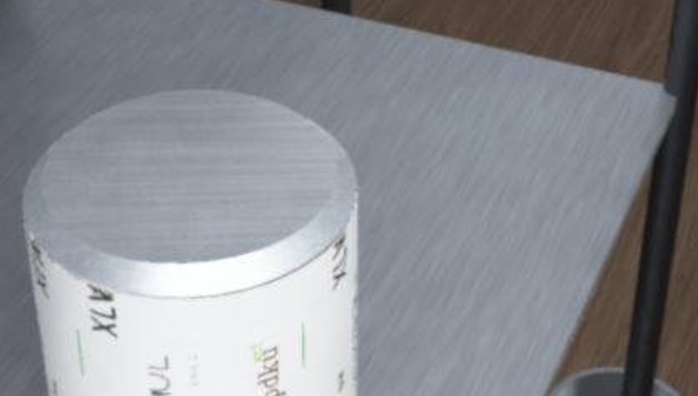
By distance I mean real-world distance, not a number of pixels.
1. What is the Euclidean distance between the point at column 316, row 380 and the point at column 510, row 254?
7 inches
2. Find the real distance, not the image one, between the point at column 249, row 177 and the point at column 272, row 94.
9.6 inches
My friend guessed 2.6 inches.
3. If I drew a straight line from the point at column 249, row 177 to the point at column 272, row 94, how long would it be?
9.6 inches
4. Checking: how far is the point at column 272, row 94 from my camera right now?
22.3 inches
